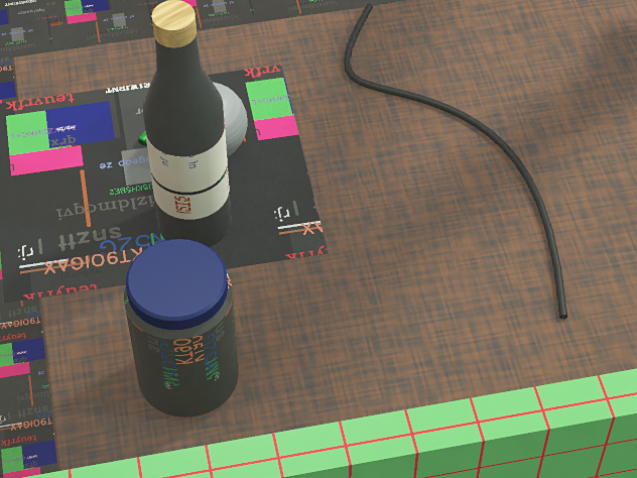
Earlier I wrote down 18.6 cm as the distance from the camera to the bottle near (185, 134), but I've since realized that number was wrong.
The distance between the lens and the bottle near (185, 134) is 110.3 cm.
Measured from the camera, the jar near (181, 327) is 102.4 cm away.
